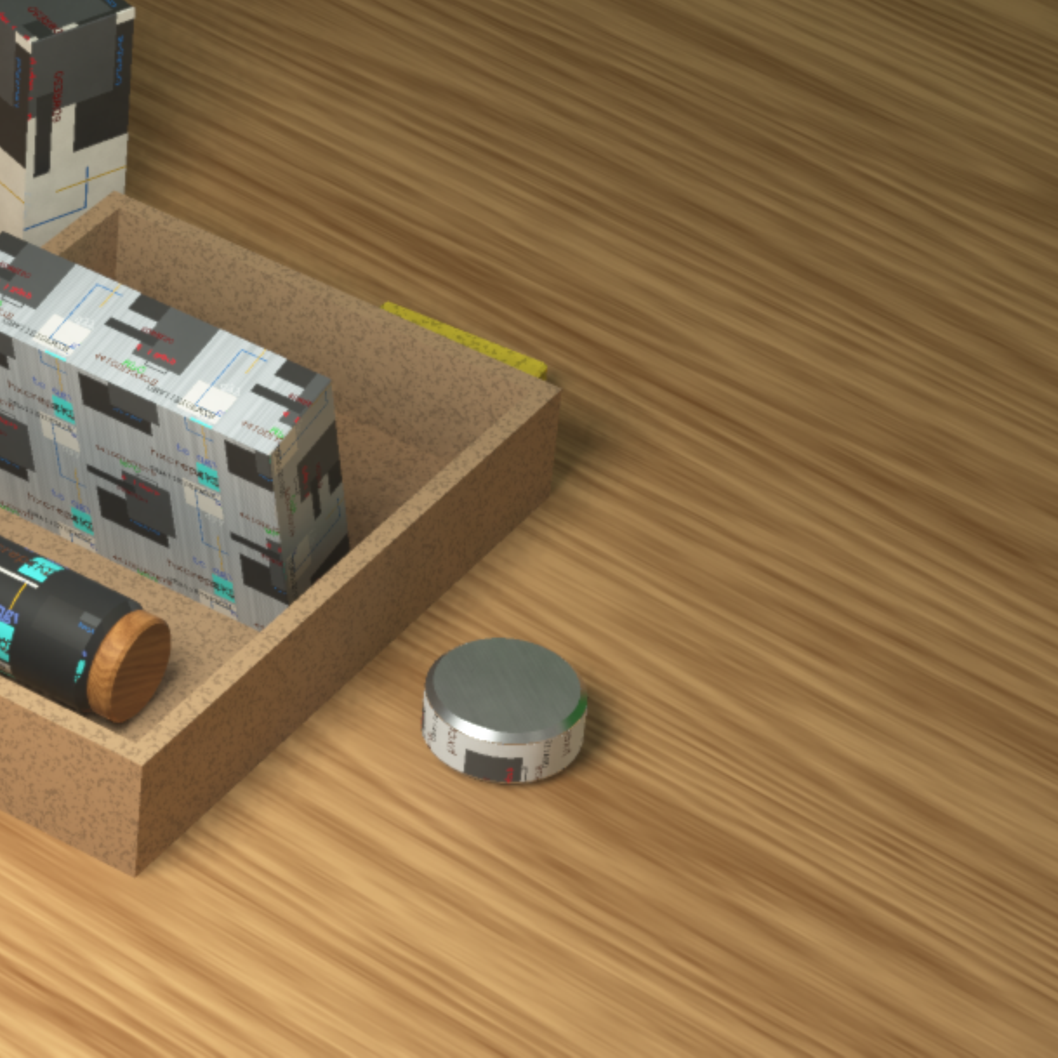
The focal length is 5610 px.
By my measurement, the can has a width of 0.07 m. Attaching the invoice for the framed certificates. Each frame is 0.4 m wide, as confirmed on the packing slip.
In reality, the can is 0.07 m wide.
